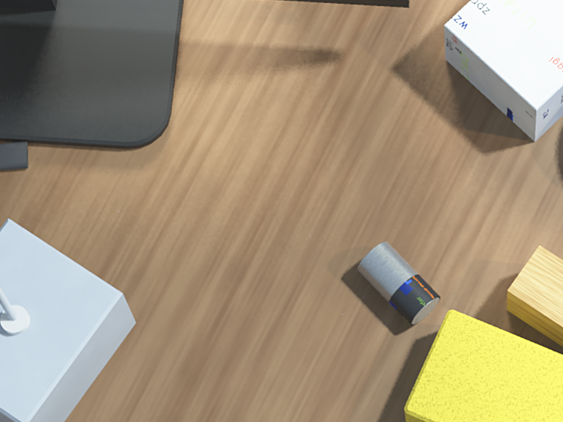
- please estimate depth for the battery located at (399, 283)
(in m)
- about 1.68 m
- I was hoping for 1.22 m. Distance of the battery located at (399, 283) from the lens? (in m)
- about 1.68 m
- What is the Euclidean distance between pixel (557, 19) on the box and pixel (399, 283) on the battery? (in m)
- about 0.19 m
